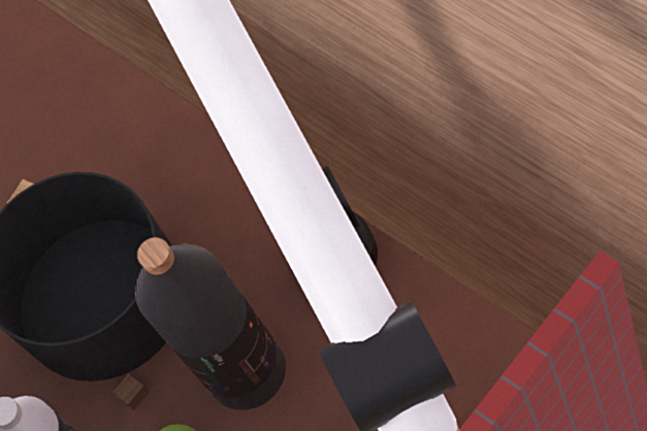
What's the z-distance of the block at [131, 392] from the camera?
The range from the camera to the block at [131, 392] is 1.92 m.

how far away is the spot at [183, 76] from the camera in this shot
Along the camera's viewing axis, the spot at [183, 76] is 2.75 m out.

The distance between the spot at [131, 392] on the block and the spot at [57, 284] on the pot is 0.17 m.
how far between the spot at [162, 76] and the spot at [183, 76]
Taking depth into account, the spot at [162, 76] and the spot at [183, 76] are 0.1 m apart.

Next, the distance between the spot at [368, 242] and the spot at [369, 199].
The 3D distance between the spot at [368, 242] and the spot at [369, 199] comes to 0.65 m.

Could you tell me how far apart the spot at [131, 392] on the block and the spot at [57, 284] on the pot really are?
A string stretched from the spot at [131, 392] on the block to the spot at [57, 284] on the pot would measure 0.17 m.

